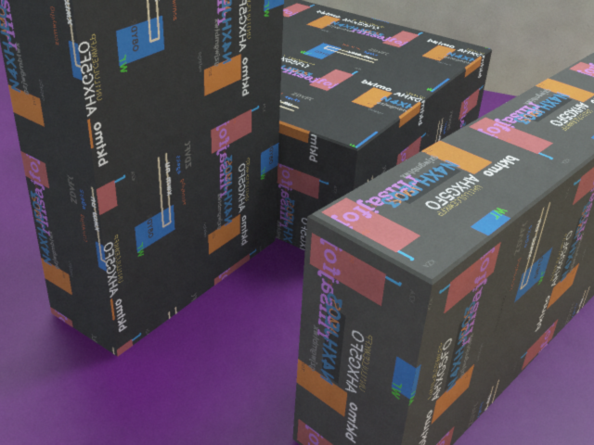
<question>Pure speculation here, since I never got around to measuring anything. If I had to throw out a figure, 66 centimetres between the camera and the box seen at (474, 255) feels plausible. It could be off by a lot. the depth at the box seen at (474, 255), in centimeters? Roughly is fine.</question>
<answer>Its depth is about 18 centimetres.</answer>
